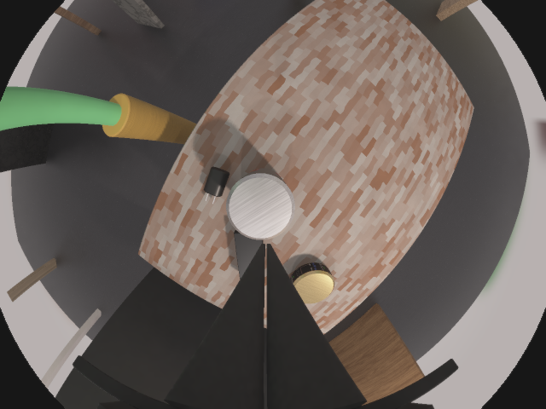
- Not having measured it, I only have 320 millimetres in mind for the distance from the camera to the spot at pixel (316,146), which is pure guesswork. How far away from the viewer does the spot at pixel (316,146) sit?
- 278 millimetres, roughly.
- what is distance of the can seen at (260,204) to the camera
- The can seen at (260,204) sits about 186 millimetres away.
